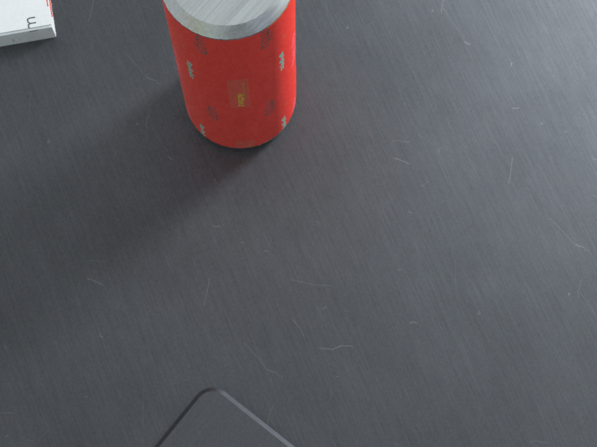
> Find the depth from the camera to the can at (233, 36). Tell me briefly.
Roughly 52.1 centimetres.
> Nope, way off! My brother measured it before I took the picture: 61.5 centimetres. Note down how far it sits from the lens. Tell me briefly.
It's 61.5 centimetres.
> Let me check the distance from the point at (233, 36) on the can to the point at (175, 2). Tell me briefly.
It comes to 3 centimetres.
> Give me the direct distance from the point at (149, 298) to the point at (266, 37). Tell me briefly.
It comes to 18.2 centimetres.
